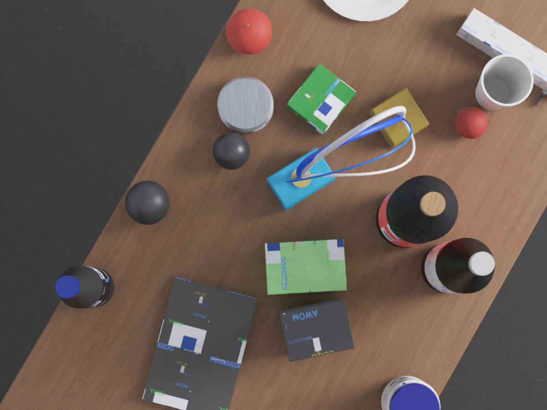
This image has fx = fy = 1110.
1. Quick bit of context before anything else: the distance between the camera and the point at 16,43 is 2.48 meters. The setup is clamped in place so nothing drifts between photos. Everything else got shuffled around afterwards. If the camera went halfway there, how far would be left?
That would be 1.24 meters.
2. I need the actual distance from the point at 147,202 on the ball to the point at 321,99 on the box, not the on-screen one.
Straight line: 0.31 meters.
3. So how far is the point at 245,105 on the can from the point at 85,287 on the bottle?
I get 0.38 meters.
